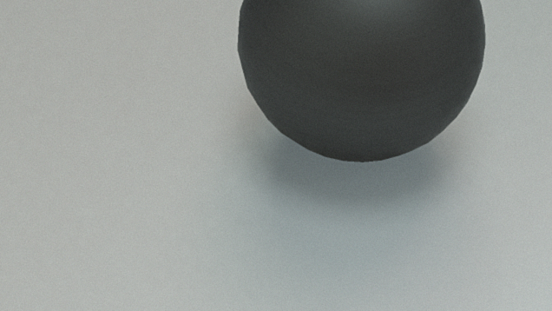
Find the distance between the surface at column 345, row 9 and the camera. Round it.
Looks like 52 cm.
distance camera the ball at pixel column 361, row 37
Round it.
That's 52 cm.
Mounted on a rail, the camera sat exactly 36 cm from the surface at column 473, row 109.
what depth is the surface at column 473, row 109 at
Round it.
The camera is 36 cm from the surface at column 473, row 109.
